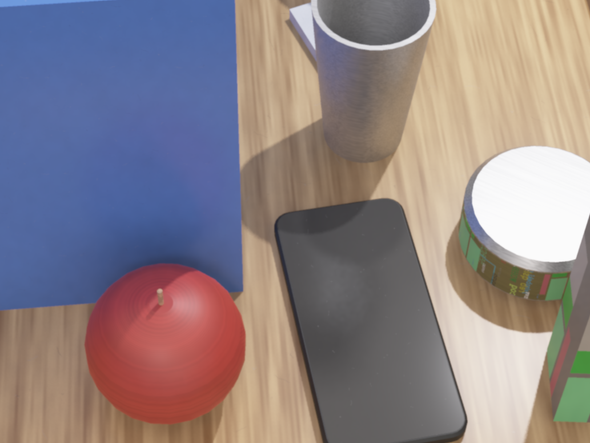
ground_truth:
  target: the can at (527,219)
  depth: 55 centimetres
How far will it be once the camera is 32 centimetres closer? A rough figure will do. 23 centimetres
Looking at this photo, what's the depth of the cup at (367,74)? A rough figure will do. About 55 centimetres
